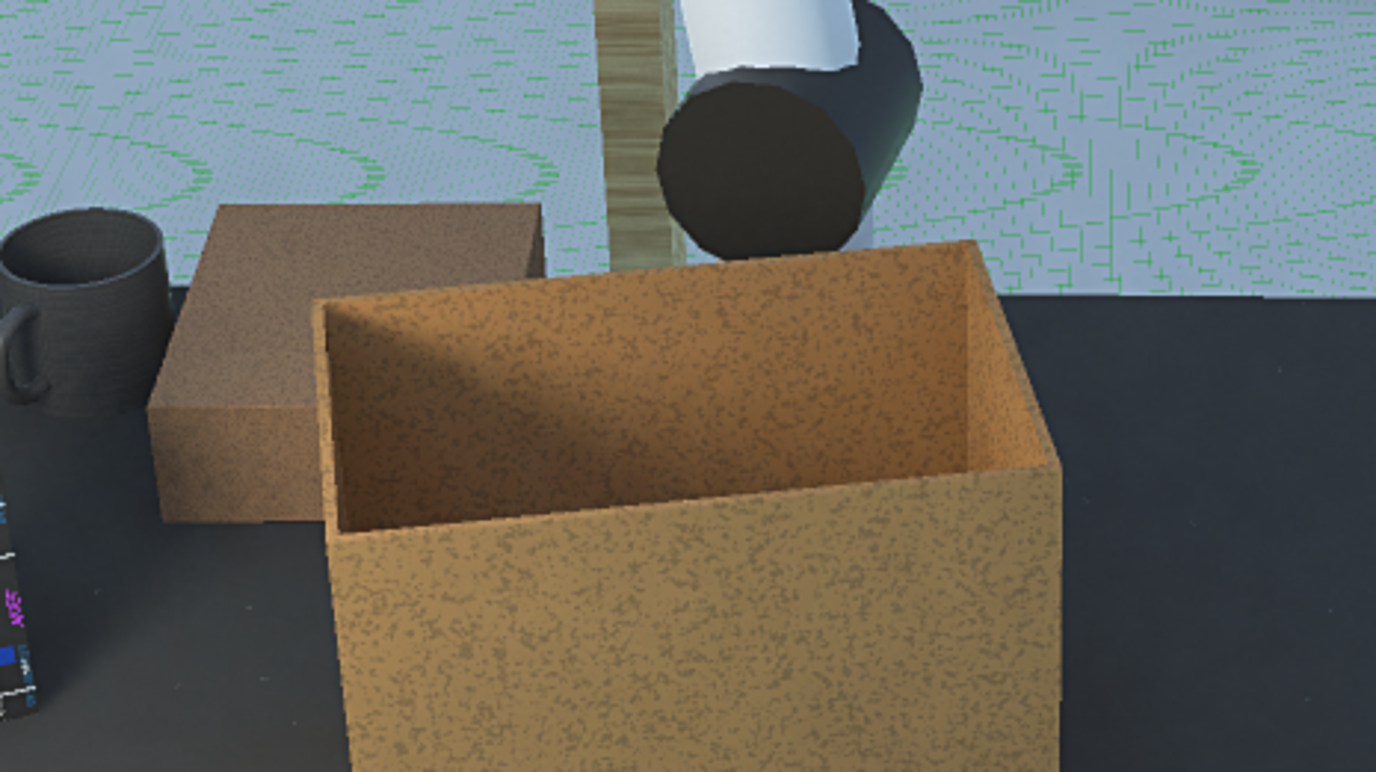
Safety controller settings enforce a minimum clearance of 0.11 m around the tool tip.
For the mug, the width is 0.09 m.
